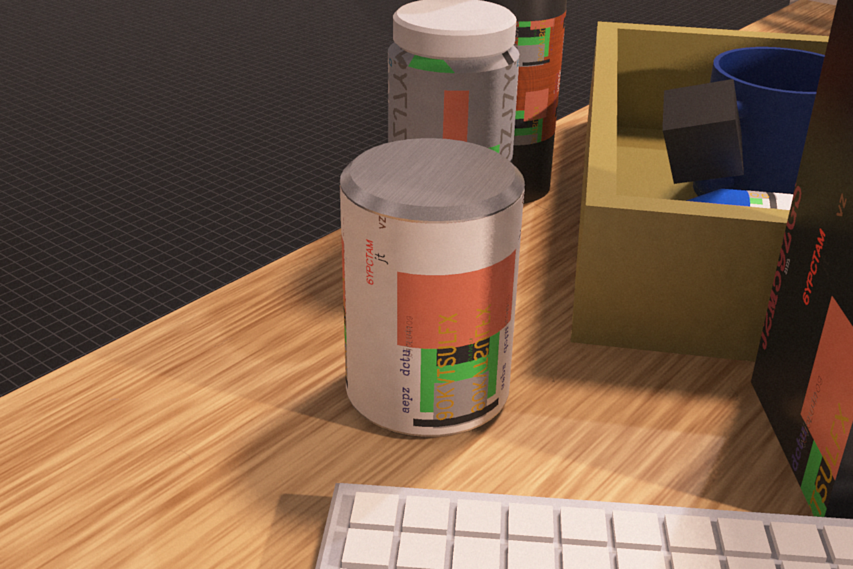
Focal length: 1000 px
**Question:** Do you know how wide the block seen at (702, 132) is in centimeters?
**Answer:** 3.8

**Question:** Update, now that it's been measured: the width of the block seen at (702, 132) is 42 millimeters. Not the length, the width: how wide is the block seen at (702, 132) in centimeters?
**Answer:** 4.2

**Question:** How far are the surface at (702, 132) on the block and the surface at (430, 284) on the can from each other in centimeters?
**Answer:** 23.3

